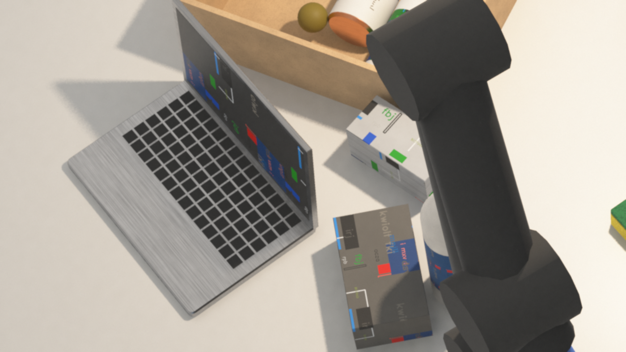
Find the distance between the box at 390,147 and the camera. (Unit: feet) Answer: 10 feet.
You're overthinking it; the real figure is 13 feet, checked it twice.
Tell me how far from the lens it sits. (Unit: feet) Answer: 13 feet.
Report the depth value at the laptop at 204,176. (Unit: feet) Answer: 13 feet.
